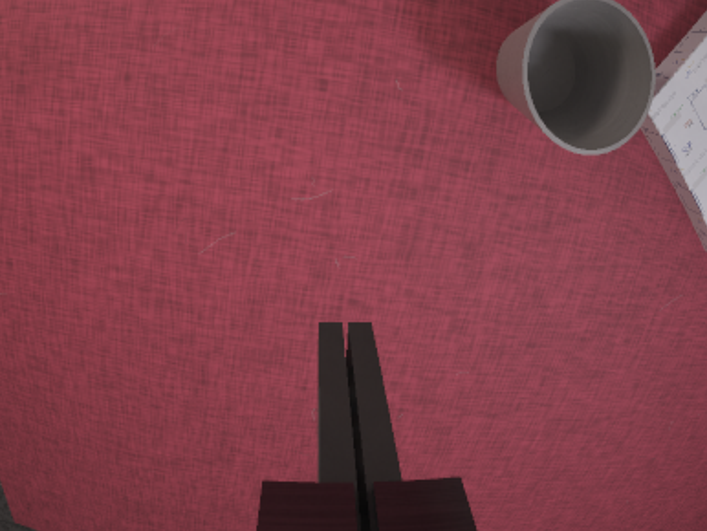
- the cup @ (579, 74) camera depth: 306 mm
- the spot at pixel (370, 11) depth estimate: 290 mm
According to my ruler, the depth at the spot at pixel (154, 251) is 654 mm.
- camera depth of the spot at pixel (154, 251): 654 mm
